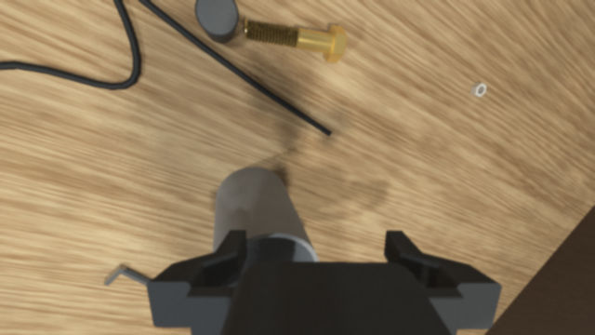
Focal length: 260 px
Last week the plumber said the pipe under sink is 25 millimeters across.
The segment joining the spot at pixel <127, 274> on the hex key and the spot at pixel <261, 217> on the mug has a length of 185 millimeters.
